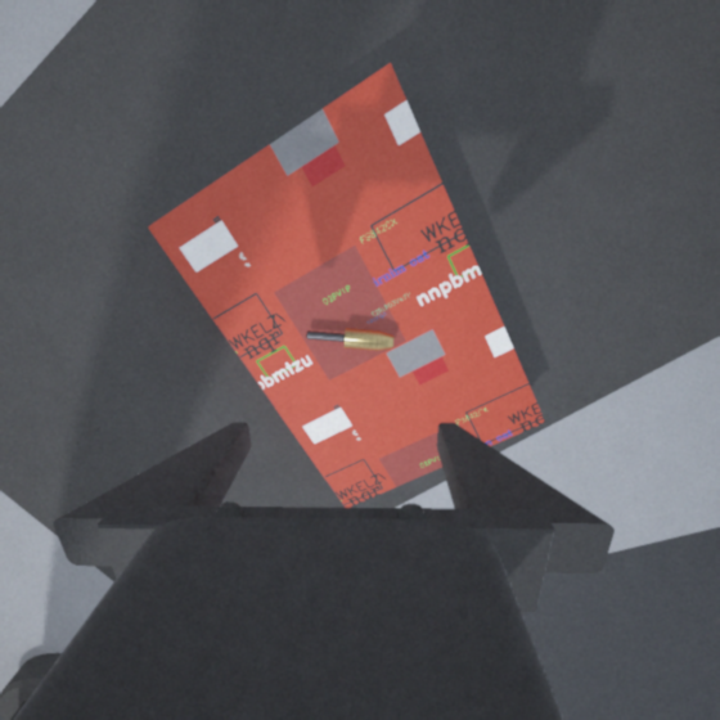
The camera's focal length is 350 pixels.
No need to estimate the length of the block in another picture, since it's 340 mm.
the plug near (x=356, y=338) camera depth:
161 mm
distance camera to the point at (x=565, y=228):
175 mm
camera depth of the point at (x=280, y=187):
148 mm
